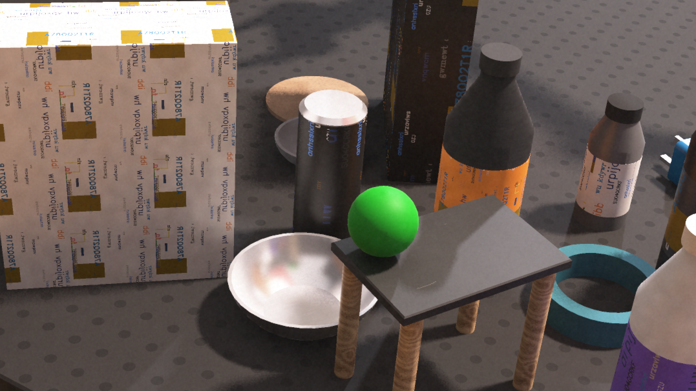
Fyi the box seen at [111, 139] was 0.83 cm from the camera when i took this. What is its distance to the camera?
0.83 cm can't be right. It looks like about 0.827 meters.
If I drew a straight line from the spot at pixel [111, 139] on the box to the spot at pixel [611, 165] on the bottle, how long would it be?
That's roughly 0.416 meters.
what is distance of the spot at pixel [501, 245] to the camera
I'd estimate 0.78 meters.
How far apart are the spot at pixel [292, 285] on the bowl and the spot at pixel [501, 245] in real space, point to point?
I get 0.198 meters.
